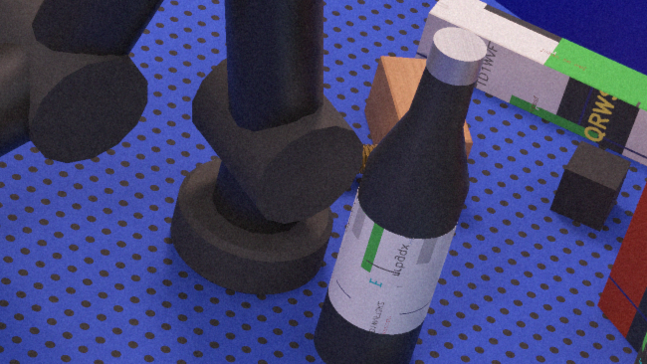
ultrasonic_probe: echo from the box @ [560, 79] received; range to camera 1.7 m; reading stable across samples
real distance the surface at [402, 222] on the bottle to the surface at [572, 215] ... 0.27 m
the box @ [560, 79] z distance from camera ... 1.7 m
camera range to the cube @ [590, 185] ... 1.62 m
